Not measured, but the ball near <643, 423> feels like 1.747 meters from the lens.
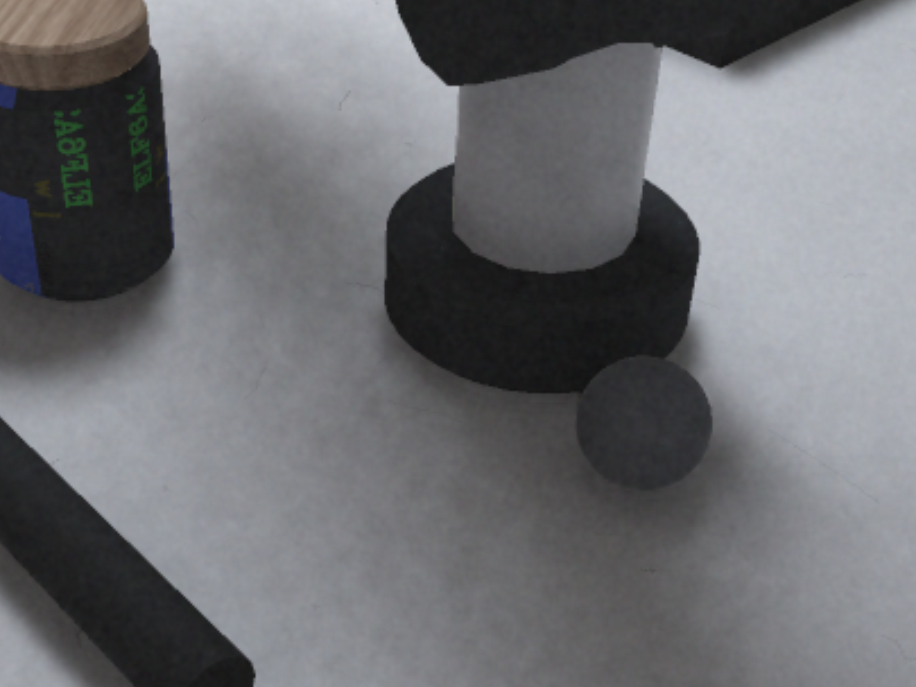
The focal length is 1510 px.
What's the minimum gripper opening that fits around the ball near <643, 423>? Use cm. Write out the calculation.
Depth ≈ 43.7 cm
Opposite edges: (575, 423), (711, 423)
Span in the image = 711 − 575 = 136 px
Actual span = depth × span in the image ÷ focal length = 43.7 × 136 ÷ 1510 = 3.9 cm
